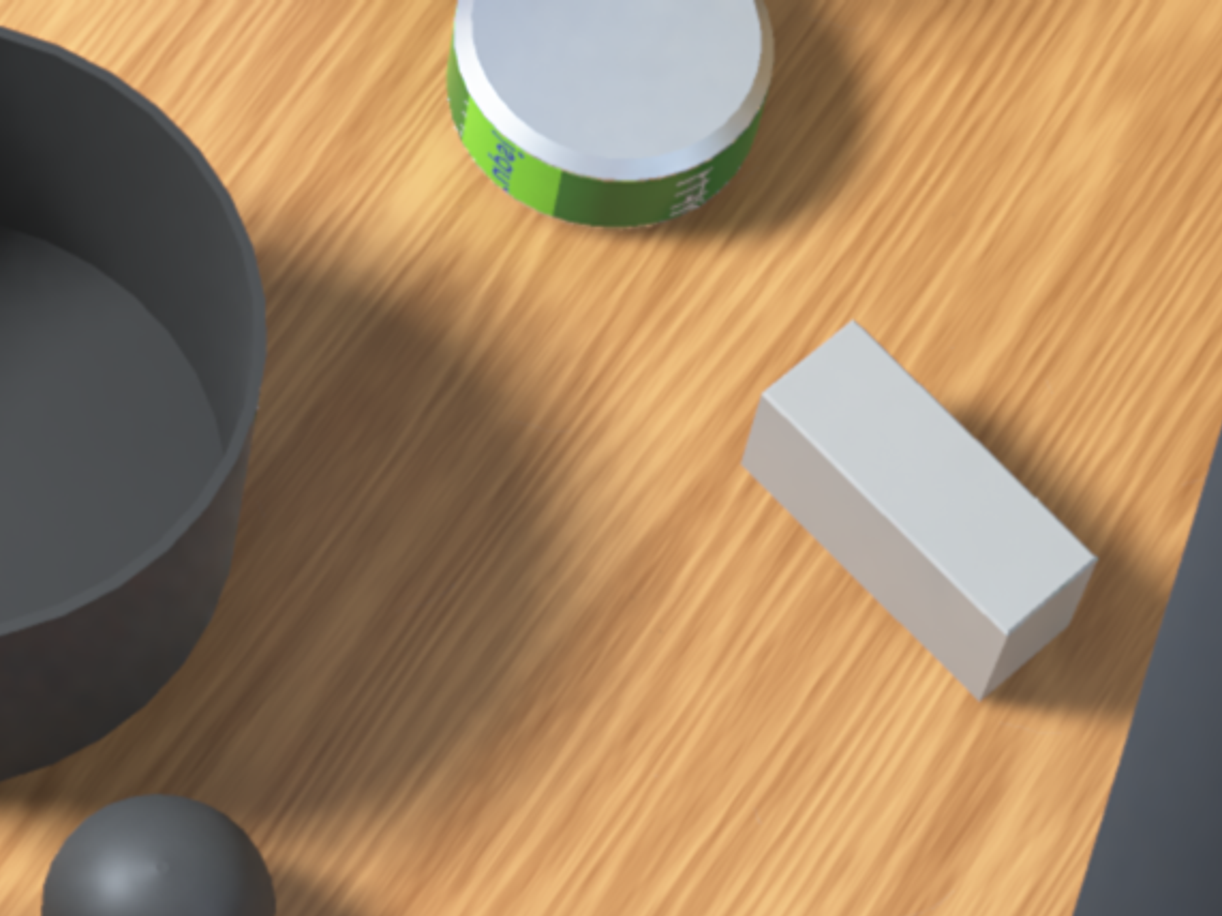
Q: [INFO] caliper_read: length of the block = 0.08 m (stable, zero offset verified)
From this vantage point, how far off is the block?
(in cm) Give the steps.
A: Physical size = 8.0 cm (as stated)
Opposite edges: (783, 374), (1050, 641)
Size in the image = √((1050 − 783)² + (641 − 374)²) = 378 px
Focal length ≈ 5350 px
Depth = focal length × physical size ÷ size in the image = 5350 × 8.0 ÷ 378 = 113.2 cm
